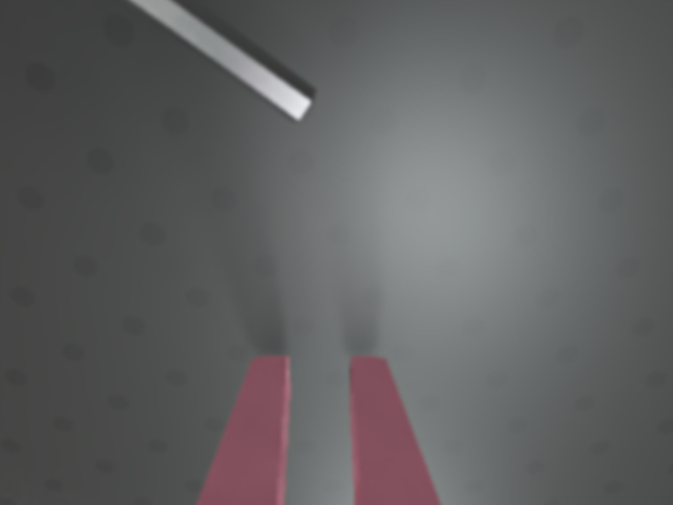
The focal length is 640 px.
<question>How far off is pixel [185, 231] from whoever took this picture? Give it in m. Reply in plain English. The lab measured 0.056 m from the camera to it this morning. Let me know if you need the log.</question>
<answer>The depth is 0.056 m.</answer>
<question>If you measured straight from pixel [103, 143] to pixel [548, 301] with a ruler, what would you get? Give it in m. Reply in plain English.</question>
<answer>I get 0.042 m.</answer>
